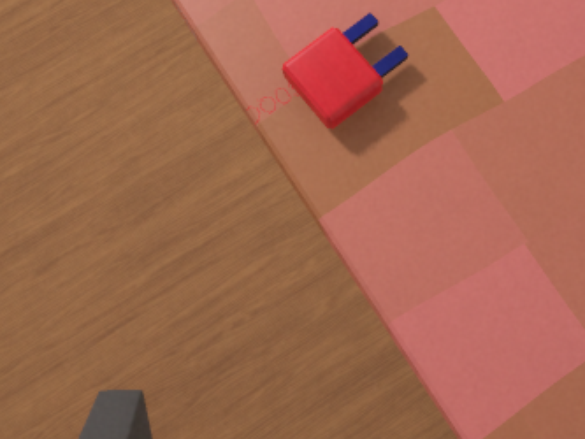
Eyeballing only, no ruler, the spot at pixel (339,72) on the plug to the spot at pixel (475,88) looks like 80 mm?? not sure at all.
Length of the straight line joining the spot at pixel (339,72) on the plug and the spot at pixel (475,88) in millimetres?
Roughly 65 mm.
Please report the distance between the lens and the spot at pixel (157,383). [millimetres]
Roughly 1151 mm.
